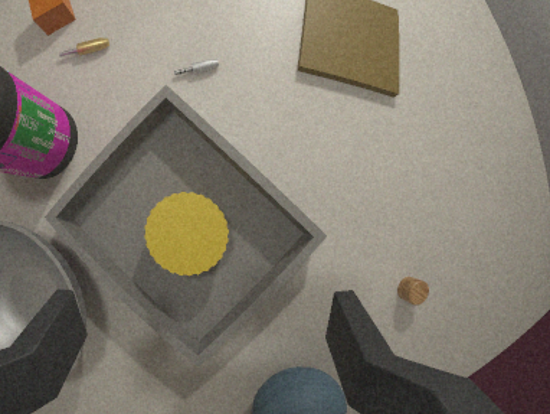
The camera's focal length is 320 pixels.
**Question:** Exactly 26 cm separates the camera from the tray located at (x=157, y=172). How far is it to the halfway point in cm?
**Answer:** 13 cm

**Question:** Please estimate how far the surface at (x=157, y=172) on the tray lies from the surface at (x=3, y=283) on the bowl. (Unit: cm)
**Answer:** approximately 20 cm

